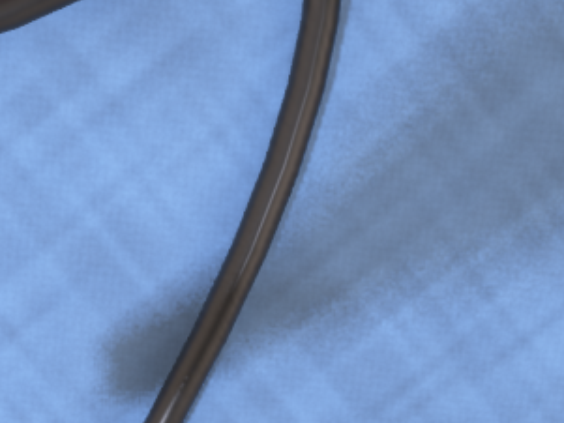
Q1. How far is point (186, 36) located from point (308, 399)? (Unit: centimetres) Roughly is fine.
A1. 7 cm.

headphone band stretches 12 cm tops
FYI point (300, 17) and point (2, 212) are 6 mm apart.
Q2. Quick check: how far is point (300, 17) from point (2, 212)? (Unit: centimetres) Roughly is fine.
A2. It looks closer to 6 cm, so I'd double-check that 6 mm.

